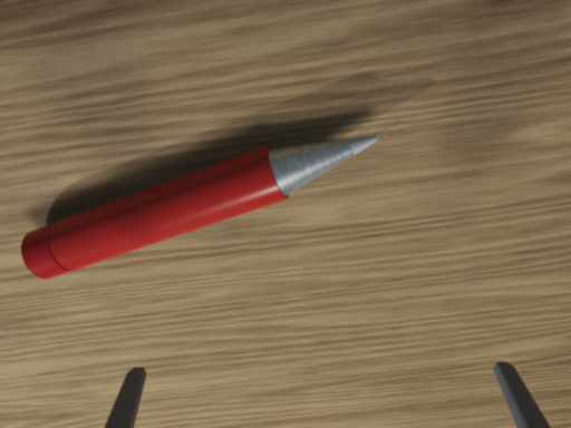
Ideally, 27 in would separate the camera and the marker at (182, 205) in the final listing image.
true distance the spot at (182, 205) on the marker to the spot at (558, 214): 5.4 in
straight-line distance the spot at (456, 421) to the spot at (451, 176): 7 in
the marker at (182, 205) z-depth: 5.7 in
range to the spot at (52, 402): 9.6 in
